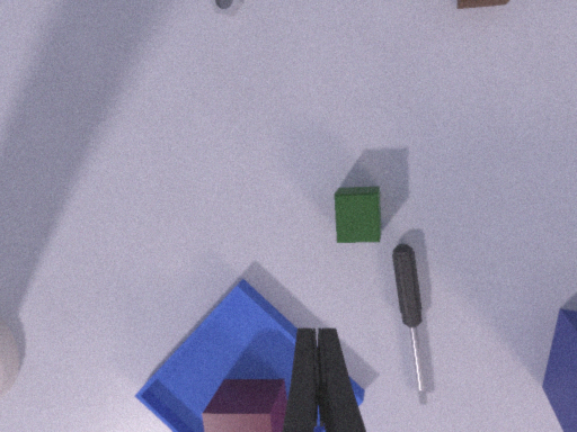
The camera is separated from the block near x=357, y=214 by 0.31 metres.
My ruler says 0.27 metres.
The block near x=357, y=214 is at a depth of 0.27 metres.
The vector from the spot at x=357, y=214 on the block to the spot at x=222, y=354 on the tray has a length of 0.12 metres.
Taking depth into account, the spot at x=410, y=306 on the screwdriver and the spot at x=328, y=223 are 0.06 metres apart.
